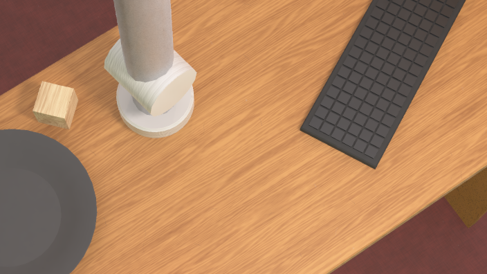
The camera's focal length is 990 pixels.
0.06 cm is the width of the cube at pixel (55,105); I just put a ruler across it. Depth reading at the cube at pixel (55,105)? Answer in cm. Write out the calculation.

0.06 cm can't be right, so I'll go by the picture.
Actual size ≈ 5.9 cm
Endpoints: (36, 100), (74, 110)
Size in the image = sqrt((74 - 36)^2 + (110 - 100)^2) = 39 px
Depth = focal length * actual size / size in the image = 990 * 5.9 / 39 = 149.8 cm
